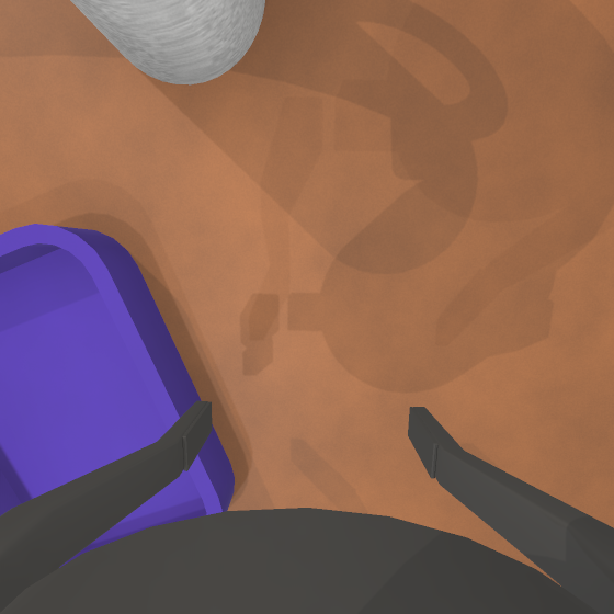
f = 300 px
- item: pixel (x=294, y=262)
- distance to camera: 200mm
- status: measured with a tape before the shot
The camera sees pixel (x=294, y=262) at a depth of 200mm.
